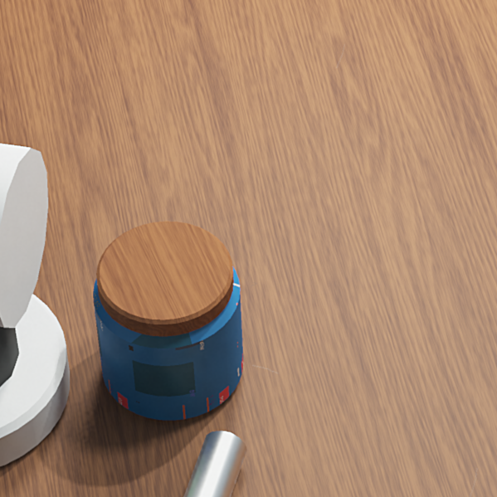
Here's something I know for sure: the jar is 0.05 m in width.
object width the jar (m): 0.05
